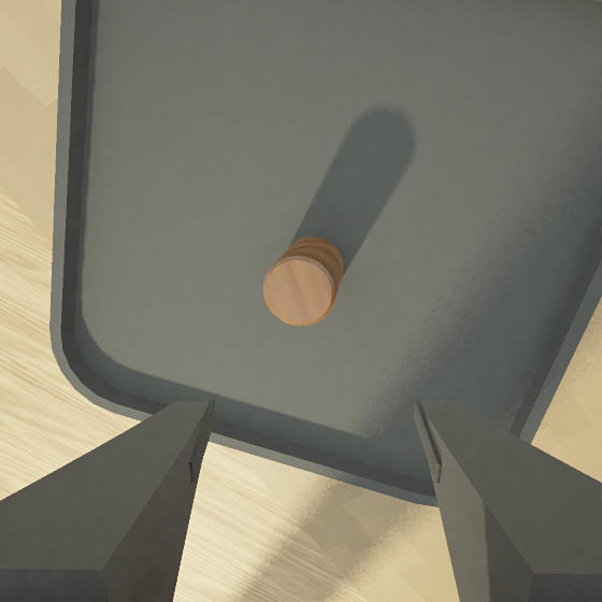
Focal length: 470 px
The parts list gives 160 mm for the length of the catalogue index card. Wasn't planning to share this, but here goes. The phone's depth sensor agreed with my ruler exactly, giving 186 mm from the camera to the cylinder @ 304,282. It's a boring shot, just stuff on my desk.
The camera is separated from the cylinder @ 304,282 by 186 mm.
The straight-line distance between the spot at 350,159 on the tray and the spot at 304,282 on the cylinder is 62 mm.
